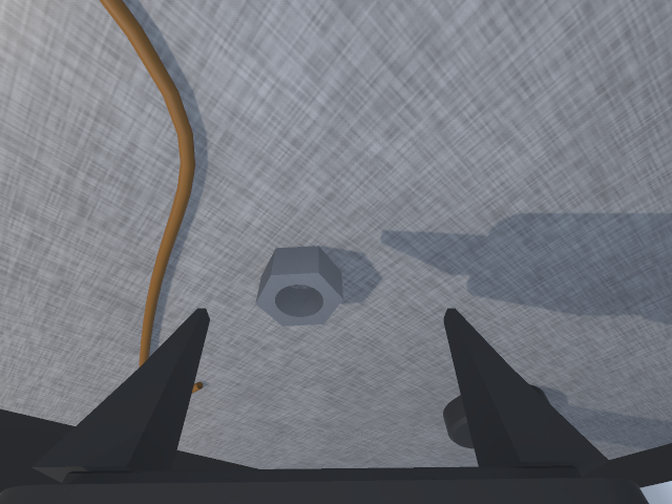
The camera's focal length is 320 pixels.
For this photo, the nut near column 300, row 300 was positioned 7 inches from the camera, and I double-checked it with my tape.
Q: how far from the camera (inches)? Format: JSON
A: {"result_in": 7}
